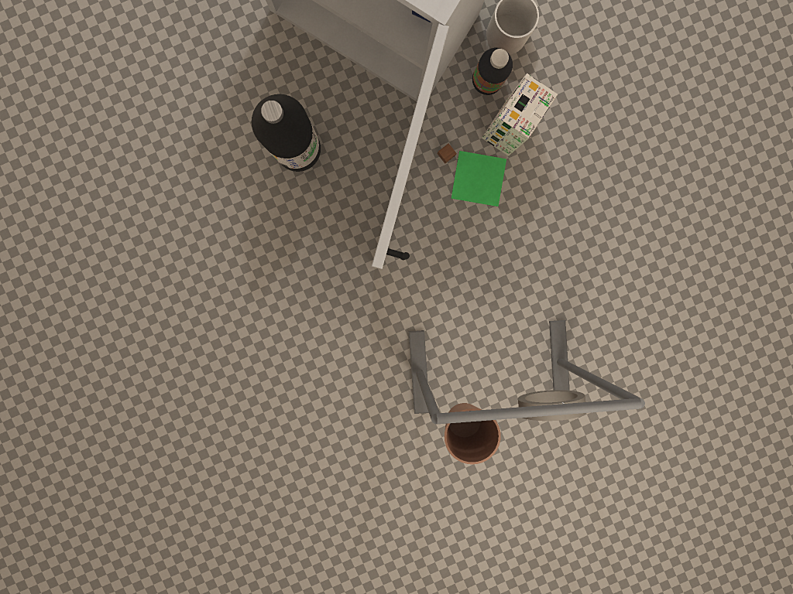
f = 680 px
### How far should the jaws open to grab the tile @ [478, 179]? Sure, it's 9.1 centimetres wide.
9.1 centimetres

